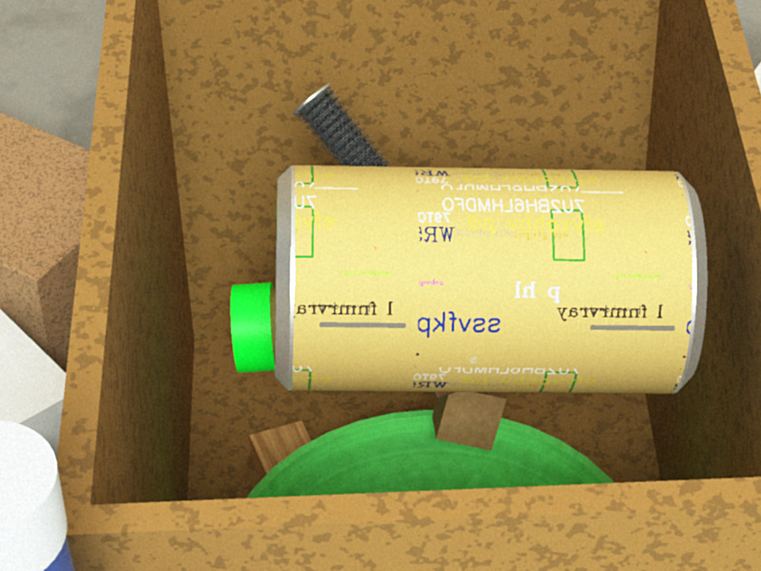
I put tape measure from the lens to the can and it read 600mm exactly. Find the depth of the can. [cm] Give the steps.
Distance from the camera = 60.0 cm (from the question)
Answer: 60.0 cm
